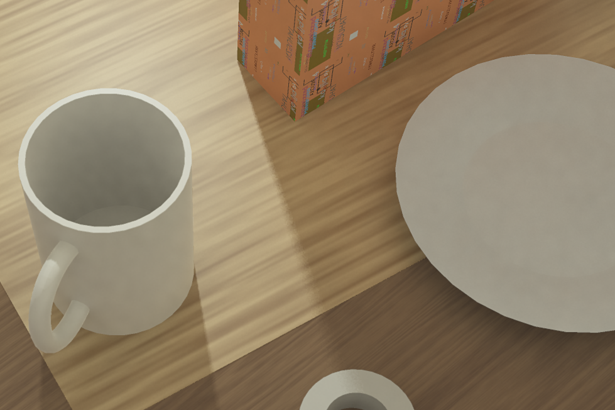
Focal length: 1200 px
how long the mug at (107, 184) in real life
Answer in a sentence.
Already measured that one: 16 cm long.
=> It's 16 cm long.
